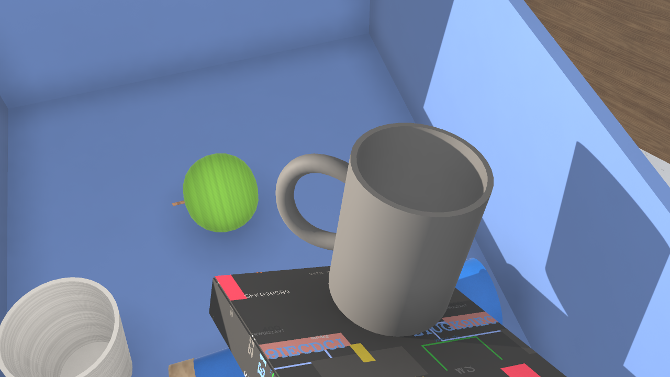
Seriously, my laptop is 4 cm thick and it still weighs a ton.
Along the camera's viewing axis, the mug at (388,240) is 29.5 cm out.
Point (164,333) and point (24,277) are 13.3 cm apart.
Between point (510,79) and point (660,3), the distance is 185.2 cm.
